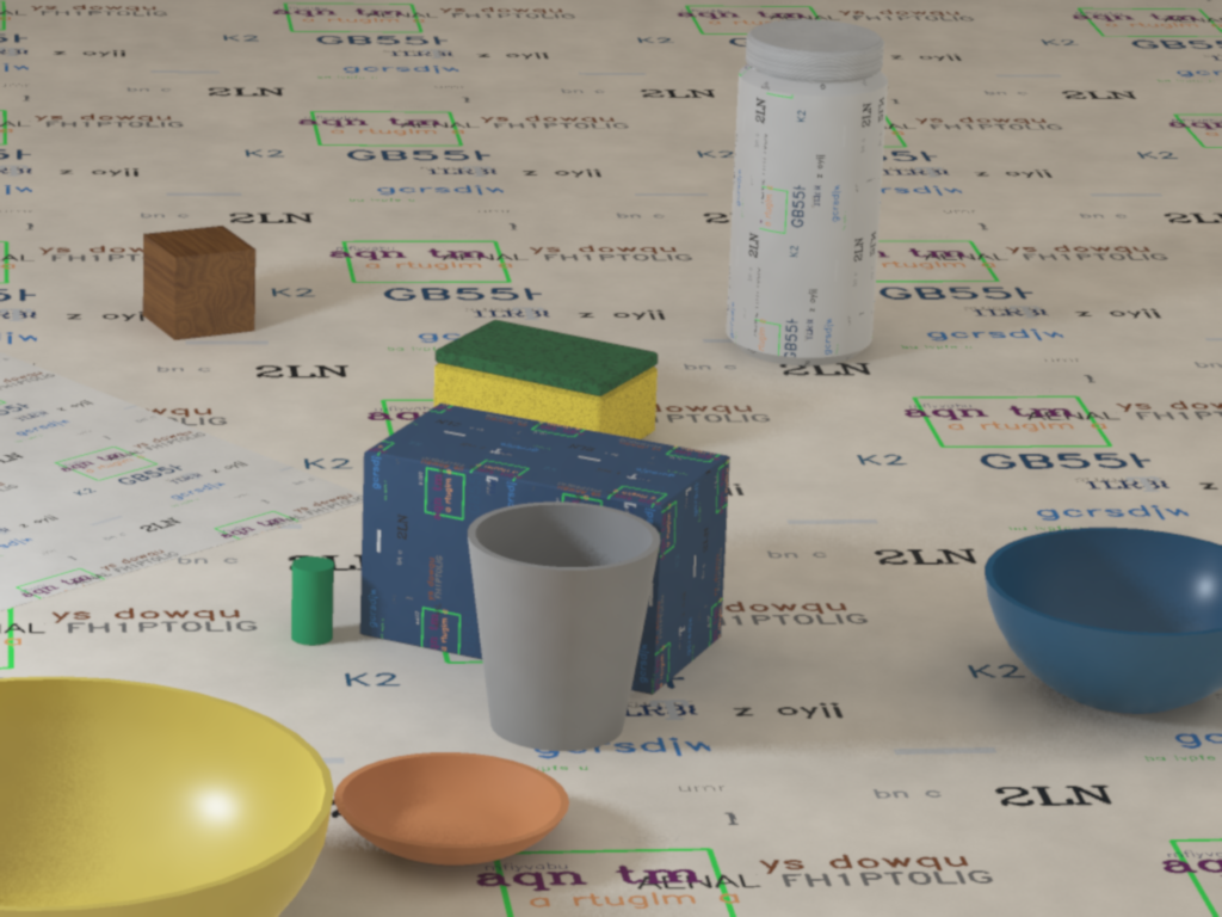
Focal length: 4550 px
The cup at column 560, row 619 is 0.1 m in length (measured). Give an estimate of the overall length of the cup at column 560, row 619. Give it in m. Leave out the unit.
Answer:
0.1
